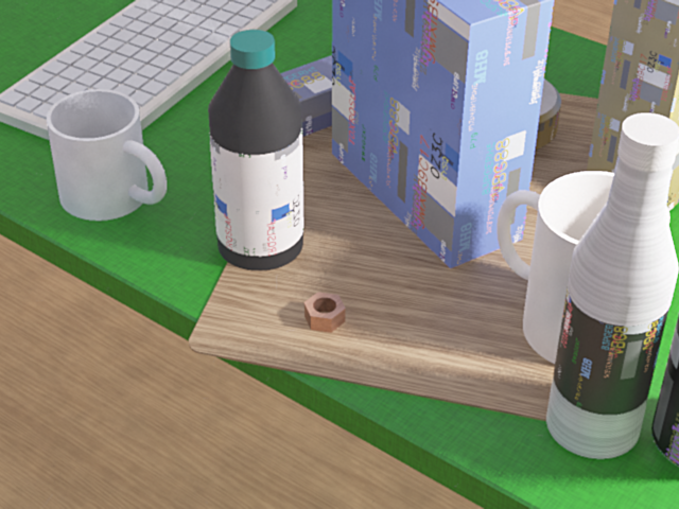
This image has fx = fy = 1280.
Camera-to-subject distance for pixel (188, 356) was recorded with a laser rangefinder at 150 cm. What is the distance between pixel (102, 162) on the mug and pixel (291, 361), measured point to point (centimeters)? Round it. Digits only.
16

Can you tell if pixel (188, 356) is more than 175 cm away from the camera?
no

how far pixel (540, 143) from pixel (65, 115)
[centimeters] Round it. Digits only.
28

